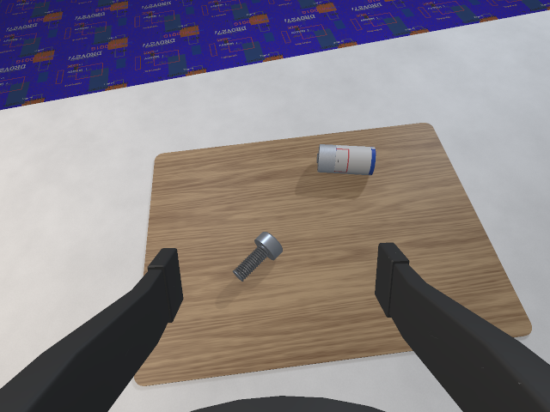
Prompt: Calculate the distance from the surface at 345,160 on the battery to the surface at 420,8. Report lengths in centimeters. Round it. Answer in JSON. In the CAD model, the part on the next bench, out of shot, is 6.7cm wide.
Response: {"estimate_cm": 166}

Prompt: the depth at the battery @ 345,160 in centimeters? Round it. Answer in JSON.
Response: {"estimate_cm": 29}

